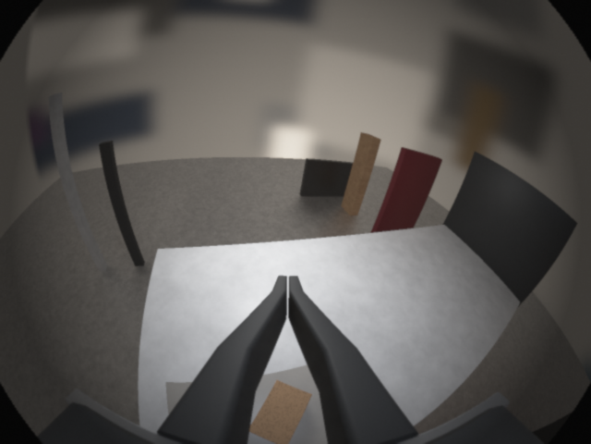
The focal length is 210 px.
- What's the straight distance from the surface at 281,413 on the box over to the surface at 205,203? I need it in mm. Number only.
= 2657
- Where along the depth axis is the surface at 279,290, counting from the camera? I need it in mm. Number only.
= 112
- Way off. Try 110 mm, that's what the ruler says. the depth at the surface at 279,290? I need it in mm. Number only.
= 110
